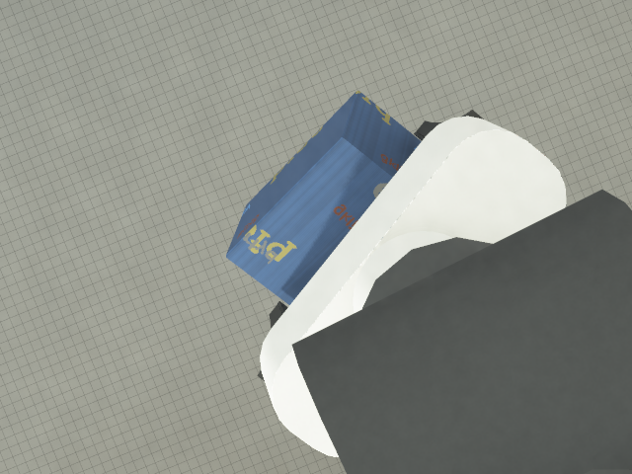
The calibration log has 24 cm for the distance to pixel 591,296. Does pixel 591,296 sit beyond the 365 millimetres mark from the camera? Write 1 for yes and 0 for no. 0
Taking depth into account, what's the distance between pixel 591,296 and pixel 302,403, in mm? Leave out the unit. 131
